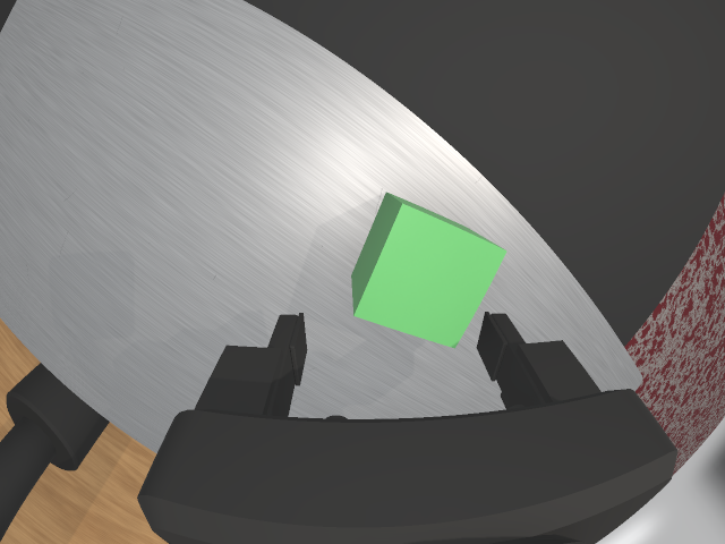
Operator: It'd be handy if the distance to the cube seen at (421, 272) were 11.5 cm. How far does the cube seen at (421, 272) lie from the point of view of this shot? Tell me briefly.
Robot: 9.8 cm from the camera.
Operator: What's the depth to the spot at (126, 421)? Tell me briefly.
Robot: Roughly 16.3 cm.
